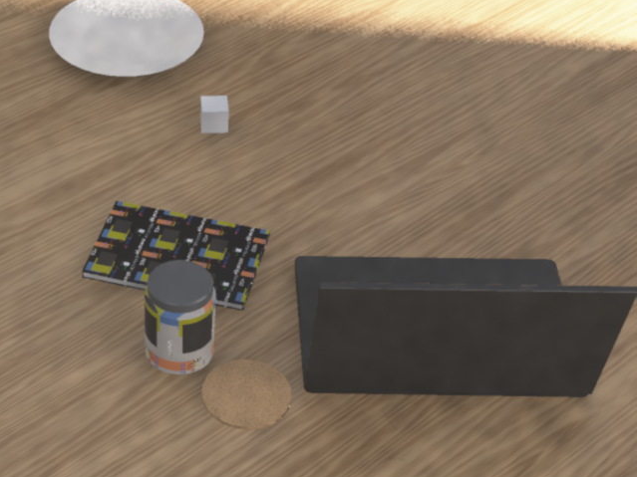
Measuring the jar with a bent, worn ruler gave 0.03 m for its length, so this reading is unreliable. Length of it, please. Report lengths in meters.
0.13 m
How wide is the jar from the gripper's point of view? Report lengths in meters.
0.08 m
